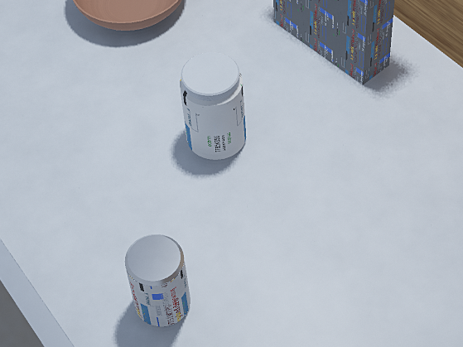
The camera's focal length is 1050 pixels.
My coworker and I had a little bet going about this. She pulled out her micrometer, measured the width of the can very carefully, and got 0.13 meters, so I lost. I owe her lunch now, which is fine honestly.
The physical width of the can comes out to 0.13 meters.
